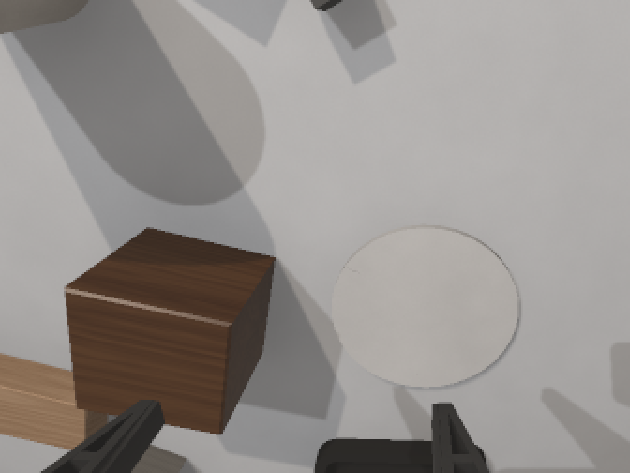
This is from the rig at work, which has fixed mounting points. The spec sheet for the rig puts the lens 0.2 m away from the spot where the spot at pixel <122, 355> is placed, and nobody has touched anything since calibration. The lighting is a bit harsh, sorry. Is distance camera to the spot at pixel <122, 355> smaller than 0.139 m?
No.
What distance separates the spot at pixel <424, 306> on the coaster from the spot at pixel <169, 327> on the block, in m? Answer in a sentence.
Measured point to point, the spot at pixel <424, 306> on the coaster and the spot at pixel <169, 327> on the block are 0.113 m apart.
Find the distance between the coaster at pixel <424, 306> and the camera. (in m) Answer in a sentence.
The depth at the coaster at pixel <424, 306> is 0.226 m.
